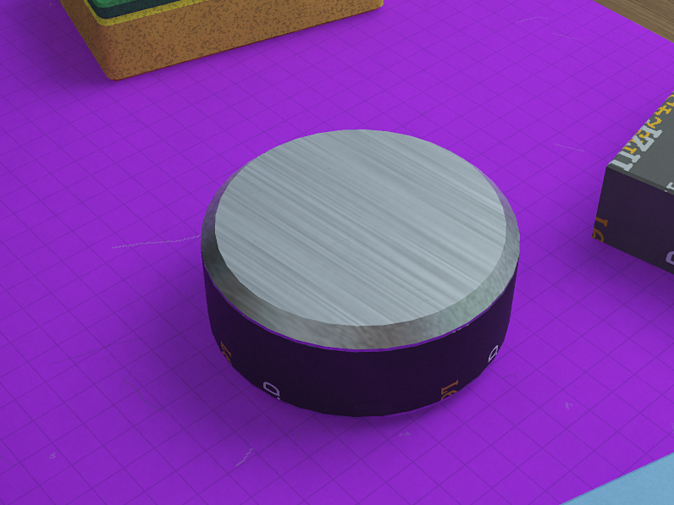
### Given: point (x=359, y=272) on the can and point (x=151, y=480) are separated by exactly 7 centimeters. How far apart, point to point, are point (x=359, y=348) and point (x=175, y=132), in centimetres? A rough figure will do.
13 centimeters

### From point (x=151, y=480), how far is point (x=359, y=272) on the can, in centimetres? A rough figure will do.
7 centimeters

